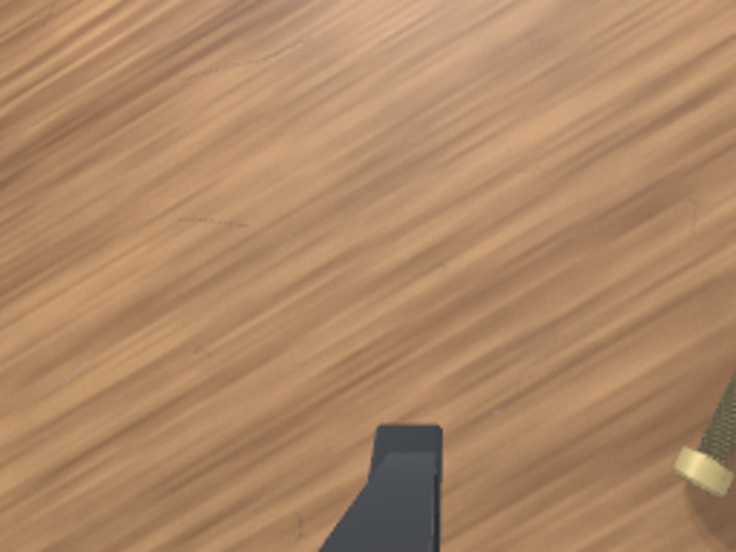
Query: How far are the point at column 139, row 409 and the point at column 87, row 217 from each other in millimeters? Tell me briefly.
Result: About 61 mm, straight-line.
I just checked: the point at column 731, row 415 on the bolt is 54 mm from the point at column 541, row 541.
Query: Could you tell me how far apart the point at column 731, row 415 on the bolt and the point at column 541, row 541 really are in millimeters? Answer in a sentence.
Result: I'll go with the given 54 mm.
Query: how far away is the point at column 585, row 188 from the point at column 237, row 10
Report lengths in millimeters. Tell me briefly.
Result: Straight line: 124 mm.
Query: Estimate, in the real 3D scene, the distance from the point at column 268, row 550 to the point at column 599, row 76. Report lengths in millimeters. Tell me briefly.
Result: Straight line: 151 mm.
